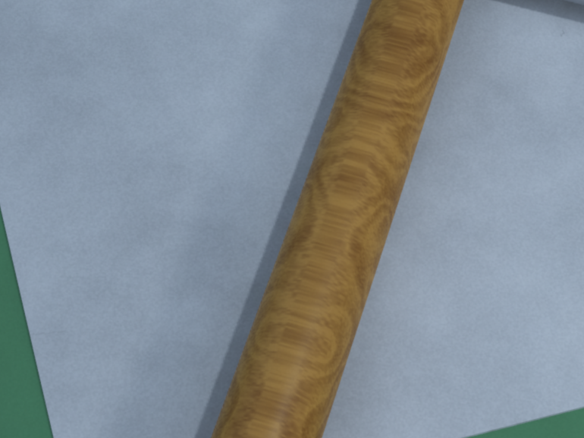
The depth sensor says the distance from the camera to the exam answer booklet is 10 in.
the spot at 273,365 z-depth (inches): 14.2
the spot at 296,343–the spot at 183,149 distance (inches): 3.3
